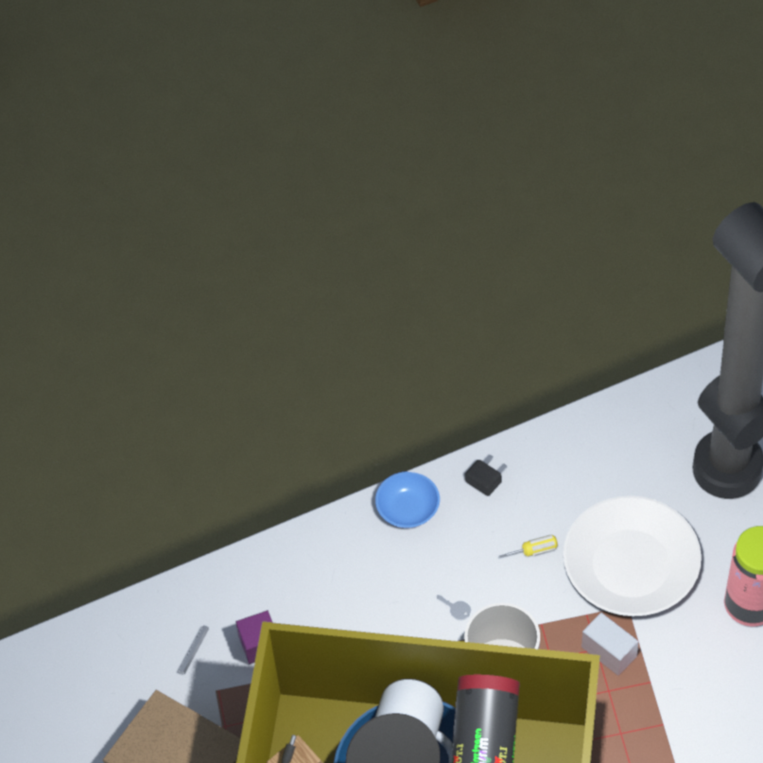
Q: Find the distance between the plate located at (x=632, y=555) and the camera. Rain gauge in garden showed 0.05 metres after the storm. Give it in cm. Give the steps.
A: Physical size ~ 16.5 cm
Opposite edges: (563, 555), (700, 555)
Size in pixels = 700 - 563 = 137 px
Focal length ~ 2250 px
Depth = focal length * physical size / size in pixels = 2250 * 16.5 / 137 = 271.0 cm
